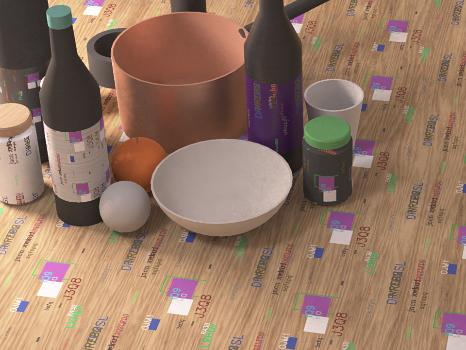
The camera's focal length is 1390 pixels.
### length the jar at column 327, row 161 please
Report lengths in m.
approximately 0.12 m

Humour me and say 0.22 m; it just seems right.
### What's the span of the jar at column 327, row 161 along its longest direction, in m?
approximately 0.12 m

